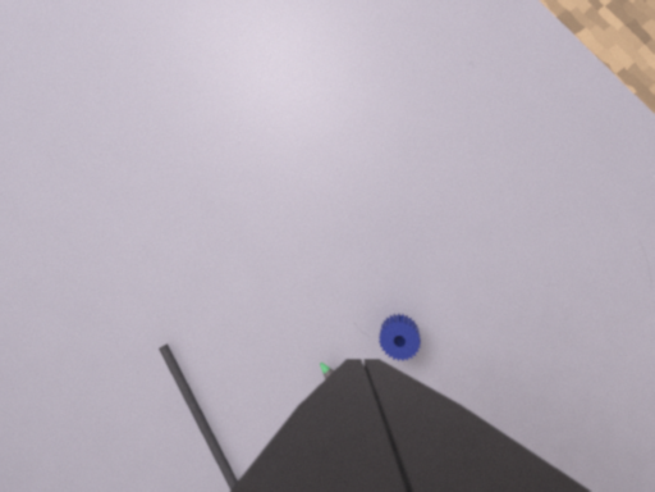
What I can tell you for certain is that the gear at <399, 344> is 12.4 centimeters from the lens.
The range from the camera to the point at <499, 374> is 12.3 centimeters.
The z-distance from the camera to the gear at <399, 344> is 12.4 centimeters.
